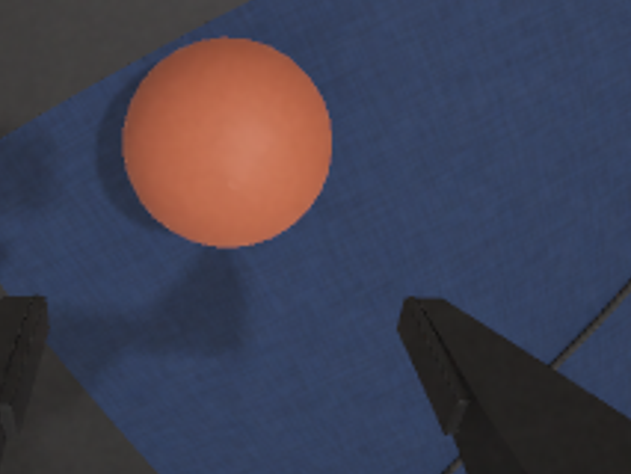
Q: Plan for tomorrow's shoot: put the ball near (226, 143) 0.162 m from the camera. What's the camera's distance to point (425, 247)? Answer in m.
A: around 0.221 m
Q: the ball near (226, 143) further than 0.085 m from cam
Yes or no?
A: yes
